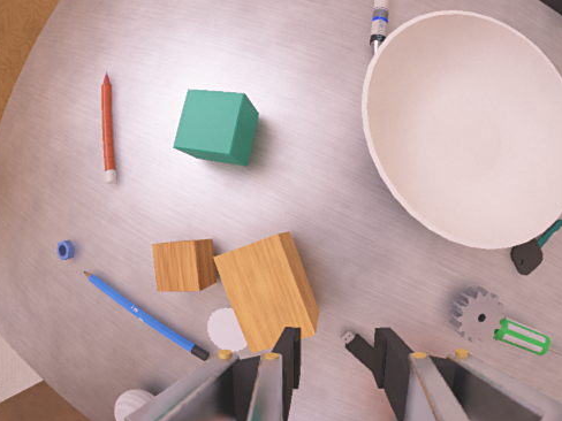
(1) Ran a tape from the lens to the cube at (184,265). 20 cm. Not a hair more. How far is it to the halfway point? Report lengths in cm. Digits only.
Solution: 10
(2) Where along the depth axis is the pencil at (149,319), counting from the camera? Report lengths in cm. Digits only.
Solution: 23.1
